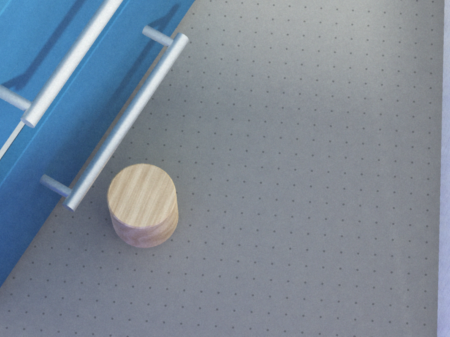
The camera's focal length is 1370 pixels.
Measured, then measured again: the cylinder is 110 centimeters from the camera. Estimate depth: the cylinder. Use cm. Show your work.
Depth: about 110.0 cm (as stated)
No estimate is needed, so the answer is 110.0 cm.
